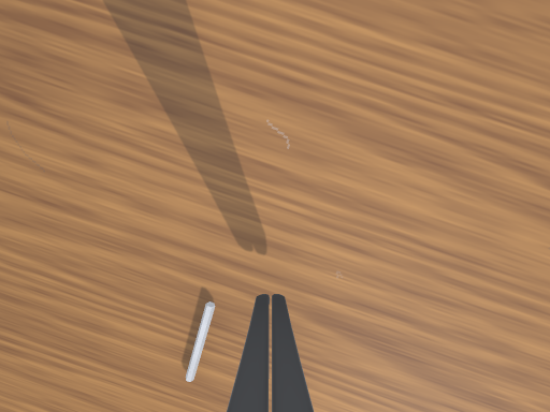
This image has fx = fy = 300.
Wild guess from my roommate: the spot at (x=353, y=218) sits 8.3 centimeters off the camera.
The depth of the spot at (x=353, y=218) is 10.7 centimeters.
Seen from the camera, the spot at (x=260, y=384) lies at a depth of 7.8 centimeters.
